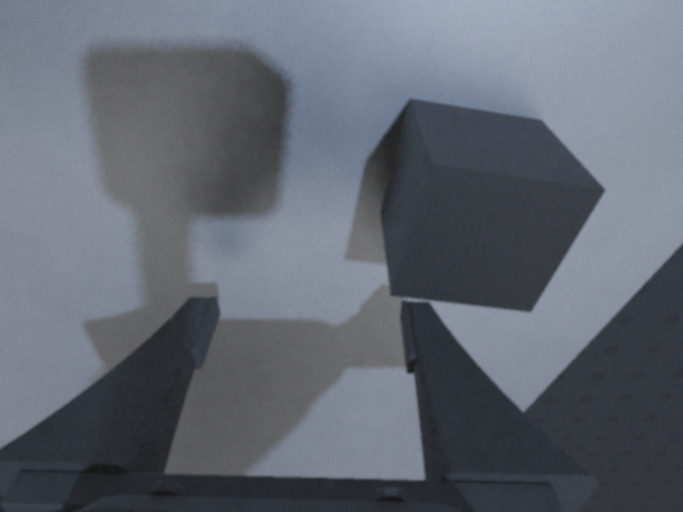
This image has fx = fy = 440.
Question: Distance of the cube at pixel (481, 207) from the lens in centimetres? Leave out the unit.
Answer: 7.8

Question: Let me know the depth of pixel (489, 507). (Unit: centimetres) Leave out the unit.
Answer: 7.2

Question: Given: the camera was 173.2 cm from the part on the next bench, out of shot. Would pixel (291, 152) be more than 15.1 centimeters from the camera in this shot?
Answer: No

